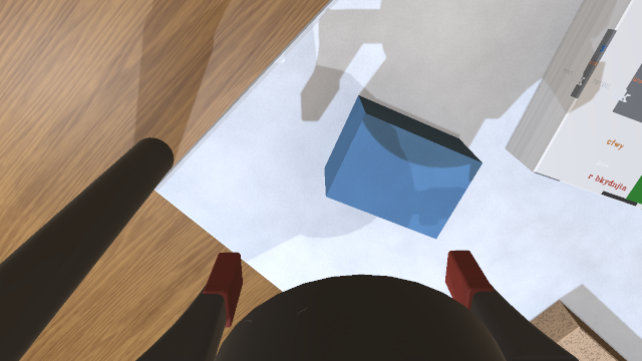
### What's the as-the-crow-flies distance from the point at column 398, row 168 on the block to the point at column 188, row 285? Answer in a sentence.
They're about 103.5cm apart.

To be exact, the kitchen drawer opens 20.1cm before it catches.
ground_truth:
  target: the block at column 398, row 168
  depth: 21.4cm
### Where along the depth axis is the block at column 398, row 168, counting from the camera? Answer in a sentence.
You said it's 21.4cm.

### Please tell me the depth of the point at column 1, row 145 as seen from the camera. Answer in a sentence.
It's 99.1cm away.

